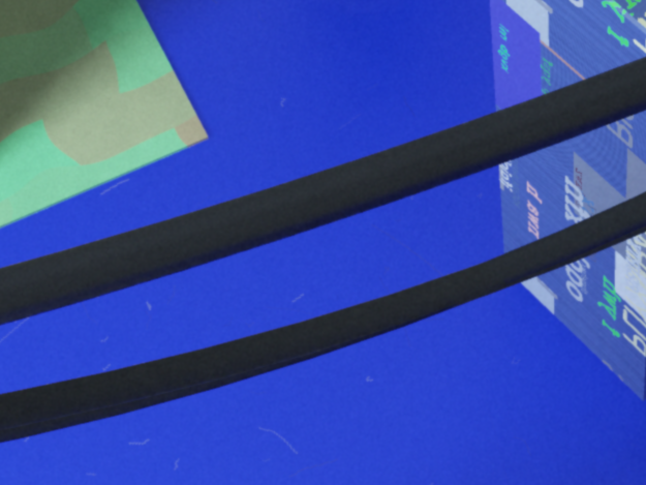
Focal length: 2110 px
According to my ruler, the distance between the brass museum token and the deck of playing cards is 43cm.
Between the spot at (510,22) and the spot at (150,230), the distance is 19cm.
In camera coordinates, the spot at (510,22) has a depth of 54cm.
